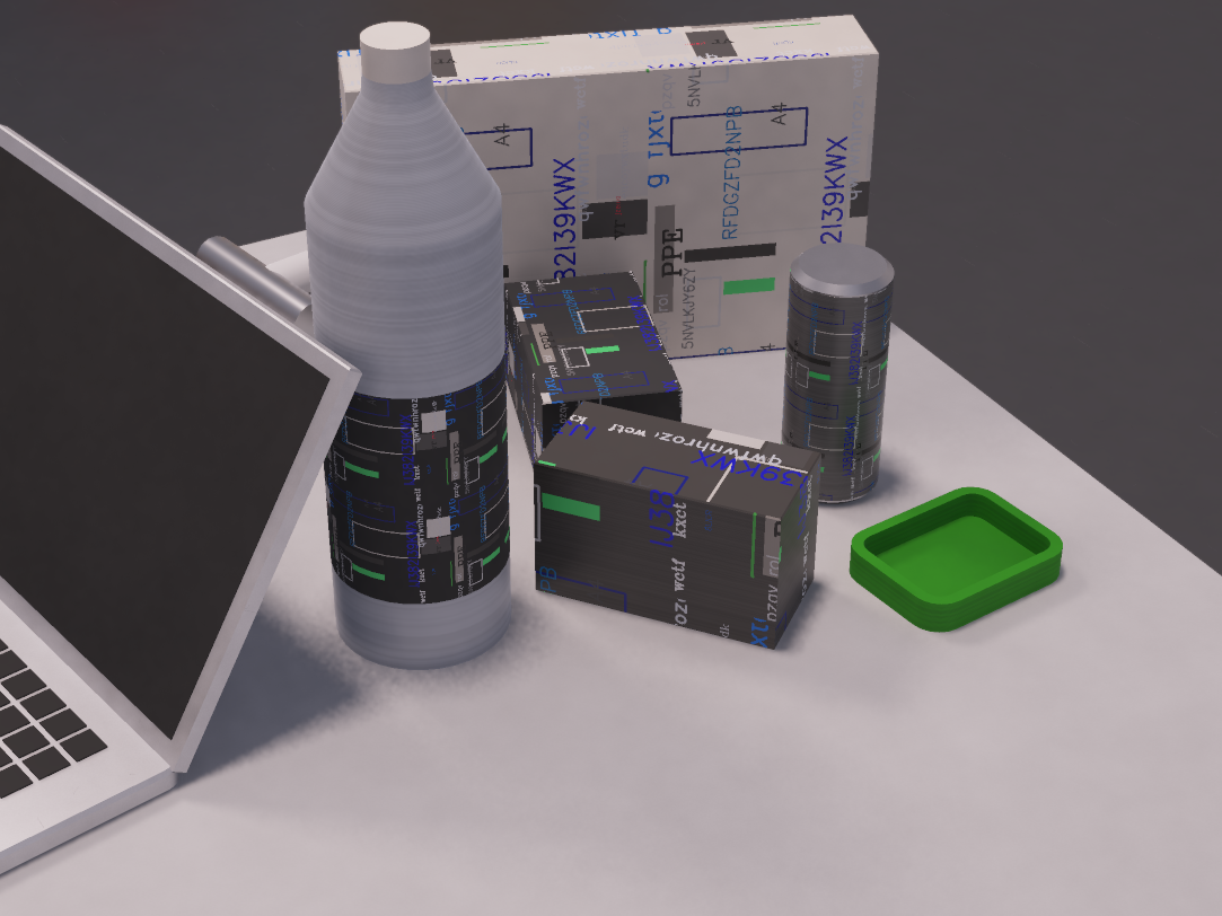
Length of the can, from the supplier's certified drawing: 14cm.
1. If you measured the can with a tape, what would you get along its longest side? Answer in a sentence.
It's 14cm, as stated.
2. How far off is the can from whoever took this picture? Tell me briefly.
Depth: 117.5cm.
